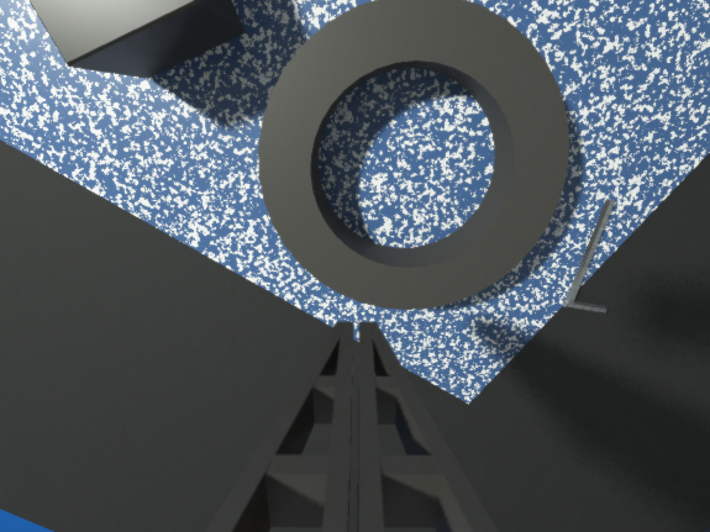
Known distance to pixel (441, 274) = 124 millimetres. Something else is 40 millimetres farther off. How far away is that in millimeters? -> 164 millimetres
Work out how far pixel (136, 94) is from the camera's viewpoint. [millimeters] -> 124 millimetres
